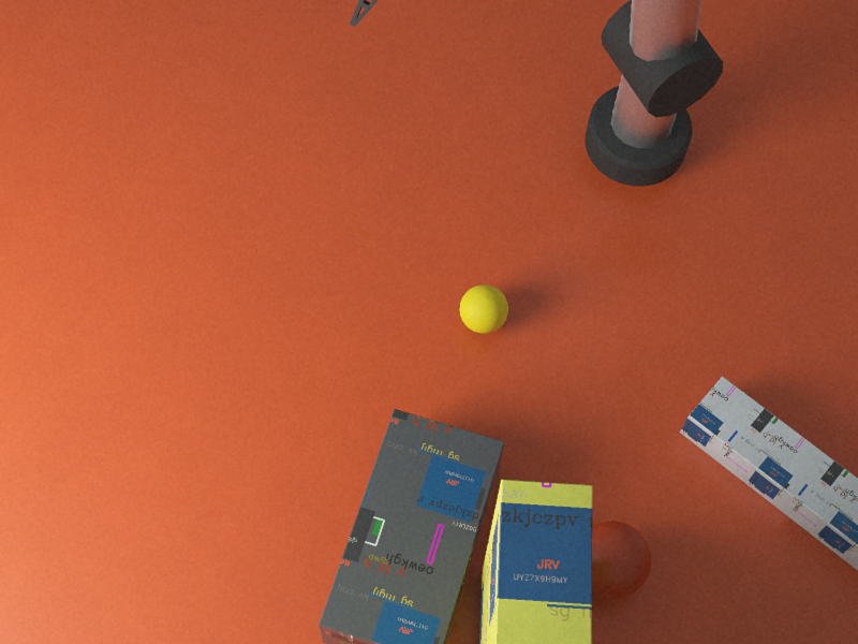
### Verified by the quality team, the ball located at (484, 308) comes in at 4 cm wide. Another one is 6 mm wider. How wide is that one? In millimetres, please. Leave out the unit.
46

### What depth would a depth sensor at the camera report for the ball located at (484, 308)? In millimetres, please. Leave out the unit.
1098

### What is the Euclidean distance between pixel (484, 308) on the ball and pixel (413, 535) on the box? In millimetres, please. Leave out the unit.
213

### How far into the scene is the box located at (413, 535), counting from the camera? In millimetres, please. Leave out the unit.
988

